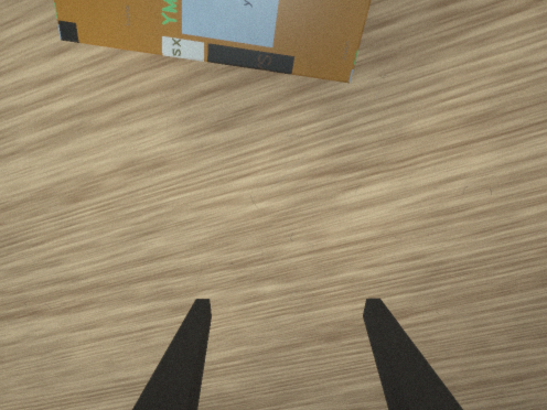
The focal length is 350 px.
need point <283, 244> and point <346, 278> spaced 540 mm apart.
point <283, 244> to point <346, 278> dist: 51 mm
